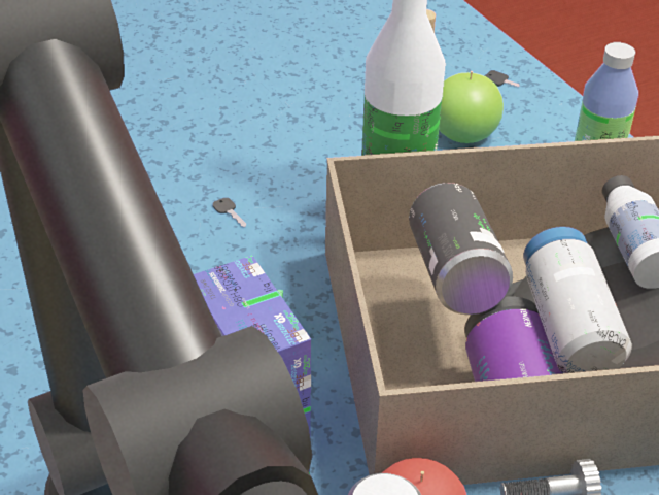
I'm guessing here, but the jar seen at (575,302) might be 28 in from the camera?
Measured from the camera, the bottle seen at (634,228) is 40 in away.
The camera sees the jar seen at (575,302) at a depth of 35 in.
